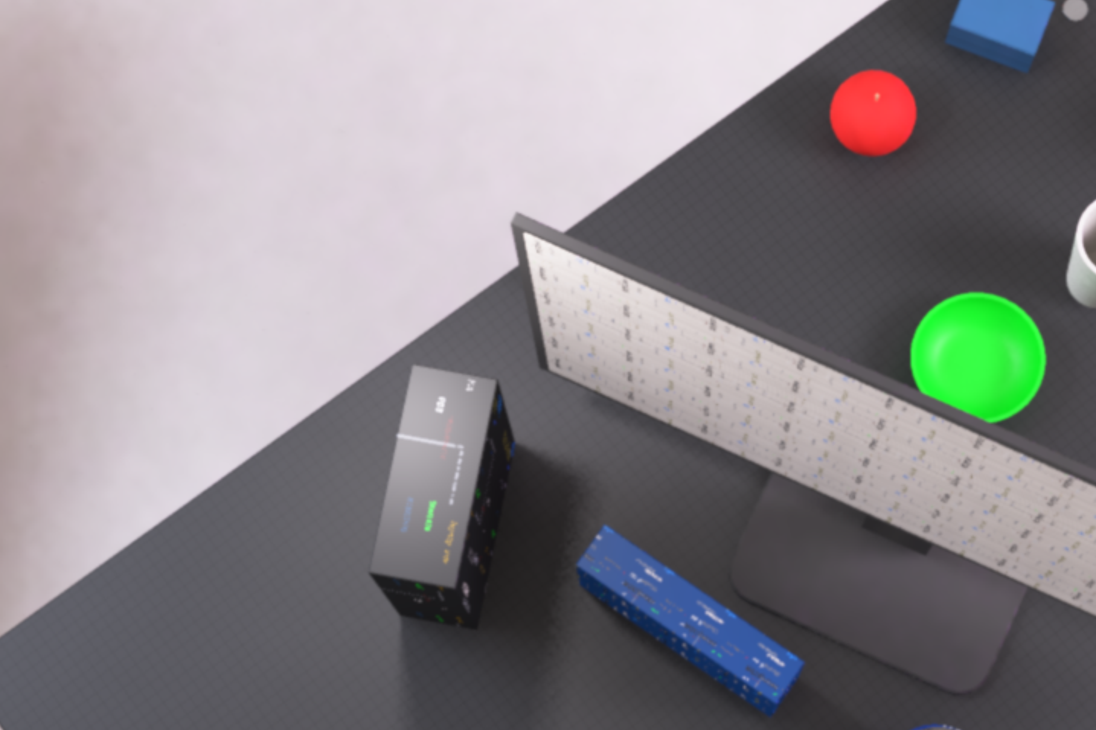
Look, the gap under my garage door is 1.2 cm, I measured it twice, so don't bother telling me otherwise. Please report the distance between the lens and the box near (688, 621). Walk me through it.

Real size ≈ 18.3 cm
Opposite edges: (585, 550), (787, 689)
Size in the image = √((787 - 585)² + (689 - 550)²) = 245 px
Focal length ≈ 2470 px
Depth = focal length × real size / size in the image = 2470 × 18.3 / 245 = 184.5 cm
